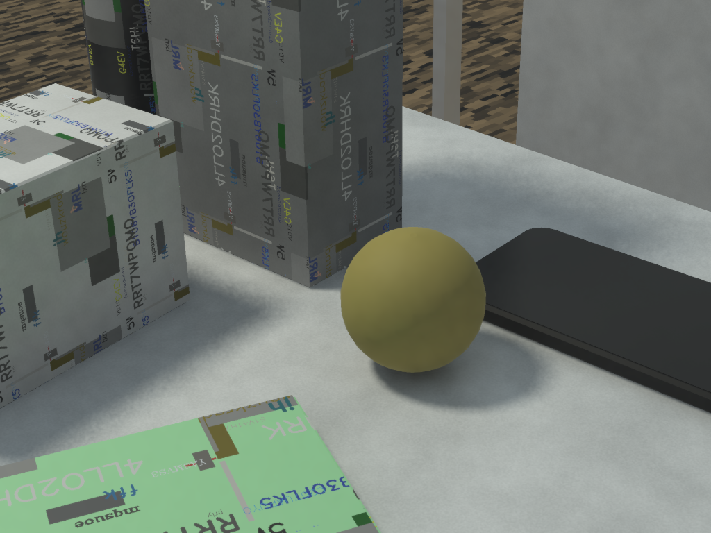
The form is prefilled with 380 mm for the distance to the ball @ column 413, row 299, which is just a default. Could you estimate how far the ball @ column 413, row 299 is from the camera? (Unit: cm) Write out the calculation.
True span ≈ 5.3 cm
Edge pixels: (361, 248), (464, 351)
Apparent span = √((464 − 361)² + (351 − 248)²) = 146 px
Focal length ≈ 1200 px
Distance from the camera = focal length × true span ÷ apparent span = 1200 × 5.3 ÷ 146 = 43.6 cm
